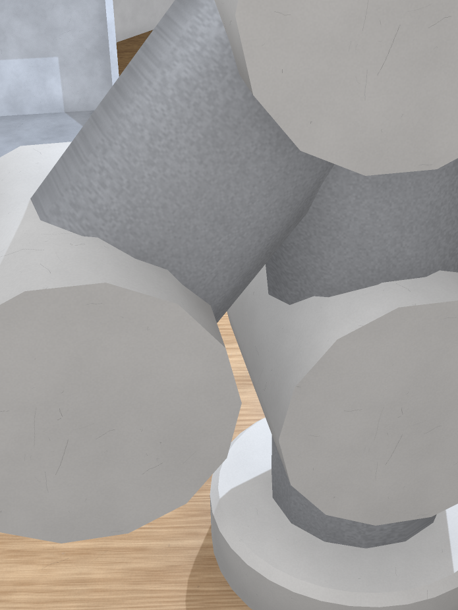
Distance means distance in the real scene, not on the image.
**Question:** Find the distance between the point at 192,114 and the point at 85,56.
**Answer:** 146.6 cm

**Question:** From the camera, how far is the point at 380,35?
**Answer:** 27 cm

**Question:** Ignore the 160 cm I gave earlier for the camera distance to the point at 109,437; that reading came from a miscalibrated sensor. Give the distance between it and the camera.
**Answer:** 30.9 cm

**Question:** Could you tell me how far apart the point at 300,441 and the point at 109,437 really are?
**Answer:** 7.6 cm

